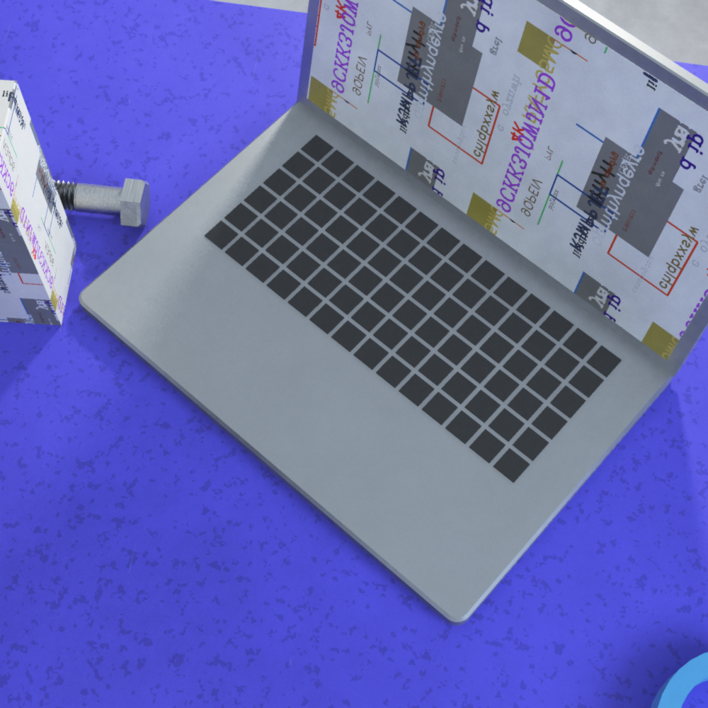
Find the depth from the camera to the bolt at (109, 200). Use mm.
The depth is 816 mm.
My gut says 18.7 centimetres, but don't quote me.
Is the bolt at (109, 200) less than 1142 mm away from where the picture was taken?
yes
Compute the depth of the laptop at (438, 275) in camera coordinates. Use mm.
About 805 mm from the camera.
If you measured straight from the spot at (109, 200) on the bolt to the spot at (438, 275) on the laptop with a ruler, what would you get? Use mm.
My estimate is 225 mm.
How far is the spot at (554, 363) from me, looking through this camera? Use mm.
Somewhere near 777 mm.
